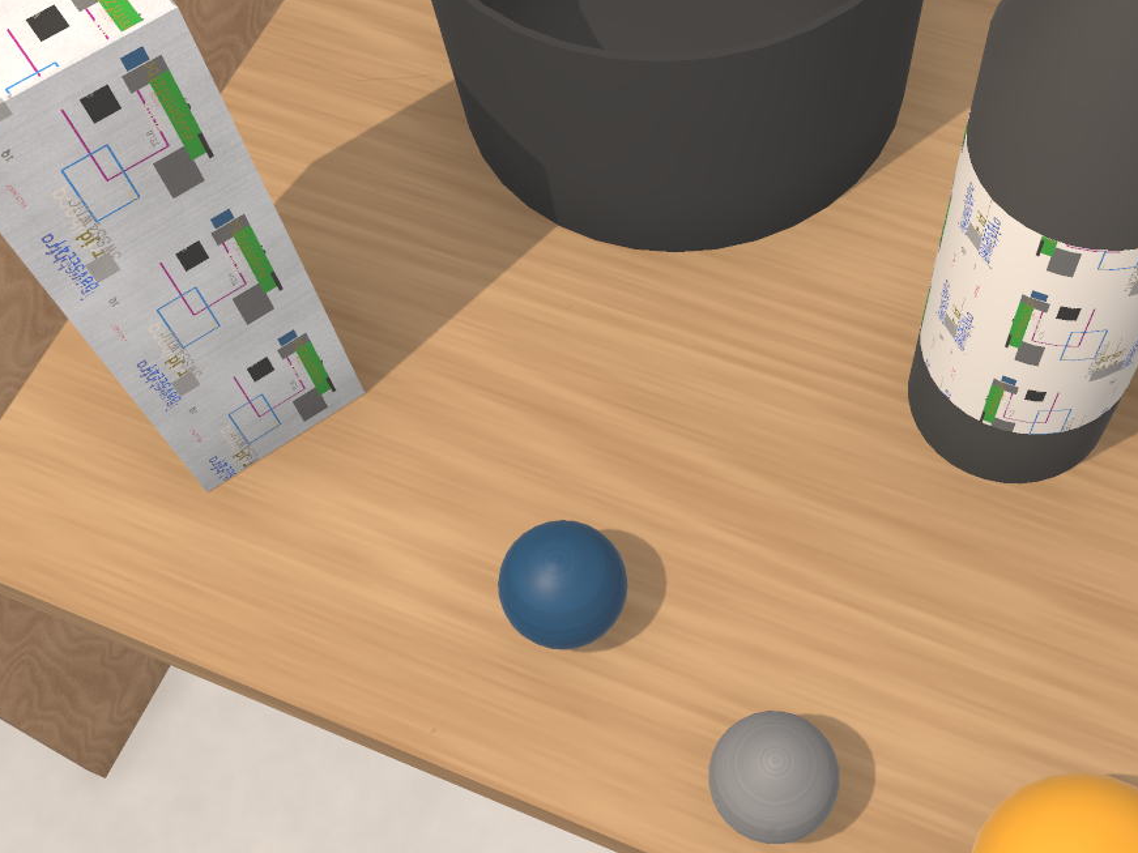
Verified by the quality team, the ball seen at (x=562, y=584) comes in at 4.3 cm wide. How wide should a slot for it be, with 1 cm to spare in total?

5.3 cm.

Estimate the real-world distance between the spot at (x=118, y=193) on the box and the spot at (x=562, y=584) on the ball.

18.1 cm.

